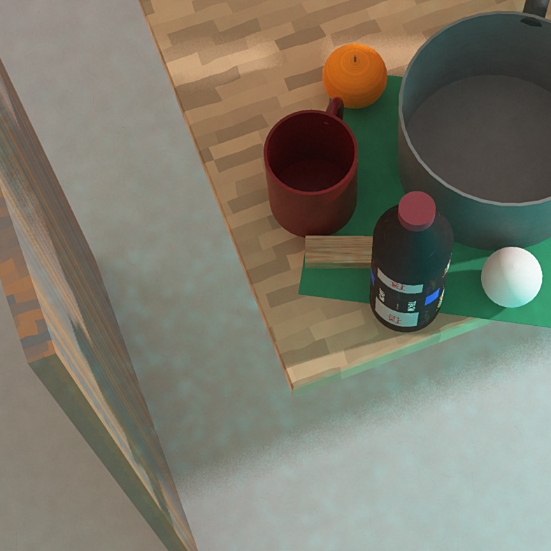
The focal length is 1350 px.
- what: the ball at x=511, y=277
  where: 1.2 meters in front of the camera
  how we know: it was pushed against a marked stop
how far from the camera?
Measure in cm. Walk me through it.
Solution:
Distance ≈ 120.0 cm (as stated)
So the depth is 120.0 cm.
